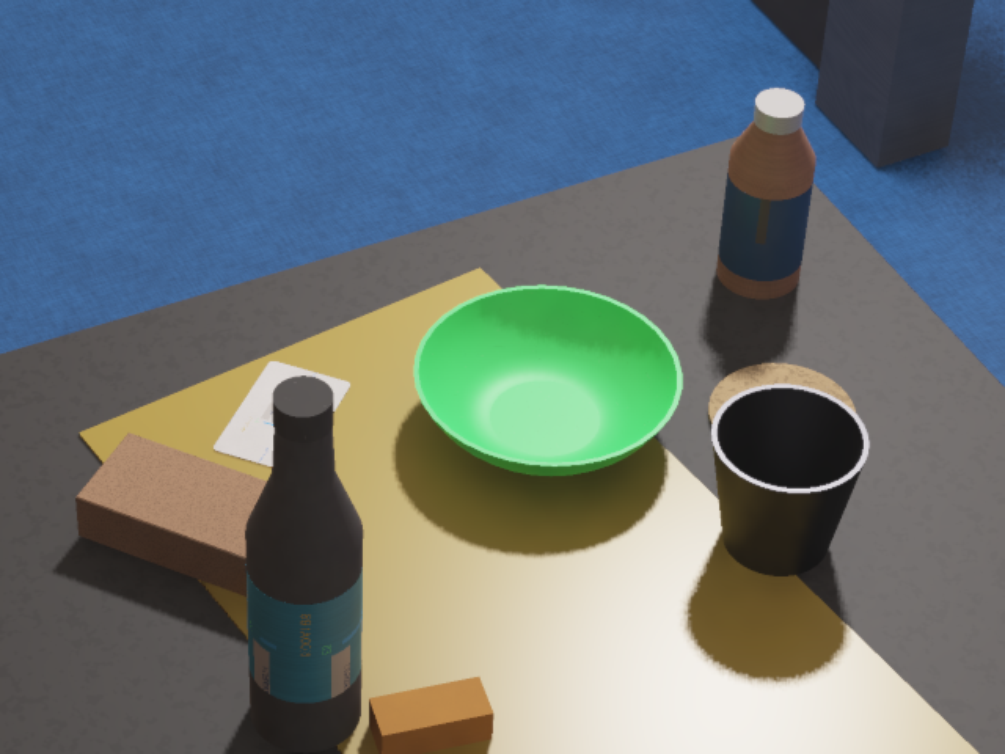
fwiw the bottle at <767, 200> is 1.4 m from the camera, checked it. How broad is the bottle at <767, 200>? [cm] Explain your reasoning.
Distance from the camera = 140.0 cm (as stated)
Opposite edges: (726, 188), (809, 199)
Span in the image = √((809 - 726)² + (199 - 188)²) = 84 px
Focal length ≈ 2880 px
True span = distance from the camera · span in the image / focal length = 140.0 · 84 / 2880 = 4.1 cm
